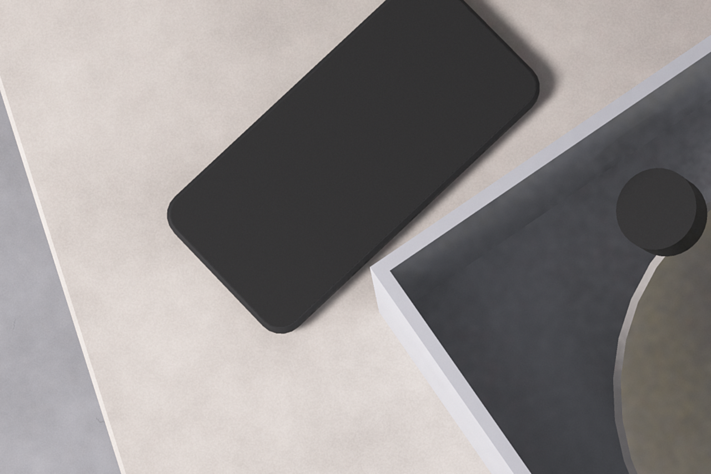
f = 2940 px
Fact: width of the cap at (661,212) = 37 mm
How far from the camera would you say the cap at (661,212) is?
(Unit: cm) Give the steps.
Real size = 3.7 cm (as stated)
Edge pixels: (623, 187), (699, 237)
Size in the image = √((699 - 623)² + (237 - 187)²) = 91 px
Depth = focal length · real size / size in the image = 2940 · 3.7 / 91 = 119.5 cm
